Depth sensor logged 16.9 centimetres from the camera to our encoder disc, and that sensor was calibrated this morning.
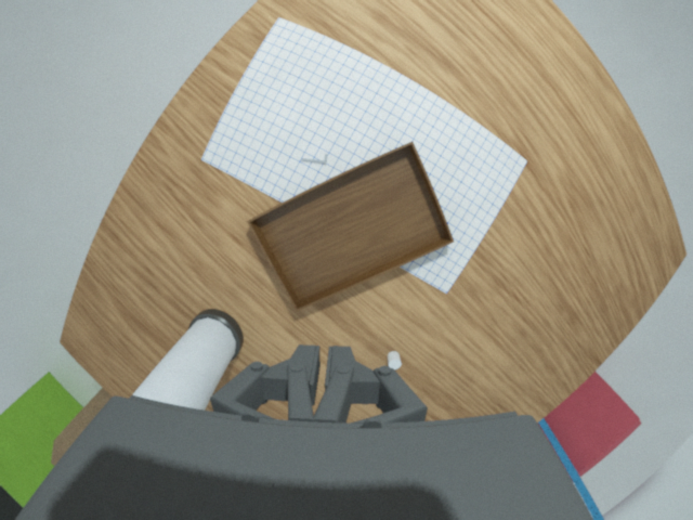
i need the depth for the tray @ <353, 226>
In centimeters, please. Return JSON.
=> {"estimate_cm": 41.2}
